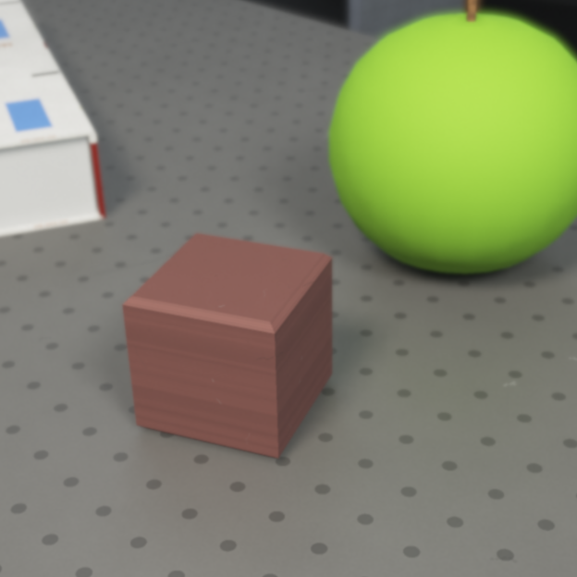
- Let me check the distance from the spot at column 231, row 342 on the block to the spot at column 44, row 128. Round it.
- 13 cm.
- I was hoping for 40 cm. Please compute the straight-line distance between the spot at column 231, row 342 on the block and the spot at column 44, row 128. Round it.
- 13 cm.
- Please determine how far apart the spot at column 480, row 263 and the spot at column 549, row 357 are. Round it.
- 3 cm.
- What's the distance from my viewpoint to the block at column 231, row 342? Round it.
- 21 cm.
